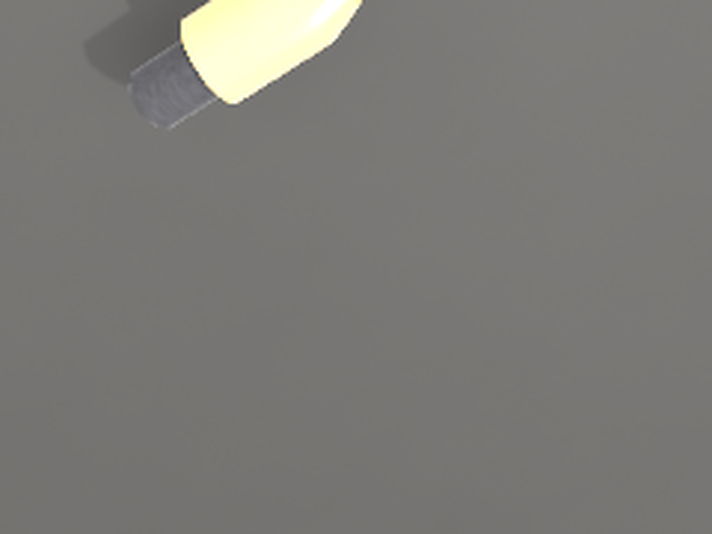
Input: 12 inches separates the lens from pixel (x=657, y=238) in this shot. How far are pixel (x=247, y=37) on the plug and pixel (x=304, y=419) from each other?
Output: about 4.6 inches
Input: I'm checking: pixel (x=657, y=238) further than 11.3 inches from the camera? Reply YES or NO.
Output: YES
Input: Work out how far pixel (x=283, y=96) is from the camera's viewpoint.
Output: about 10.7 inches
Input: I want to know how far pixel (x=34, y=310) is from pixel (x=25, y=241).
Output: about 0.8 inches
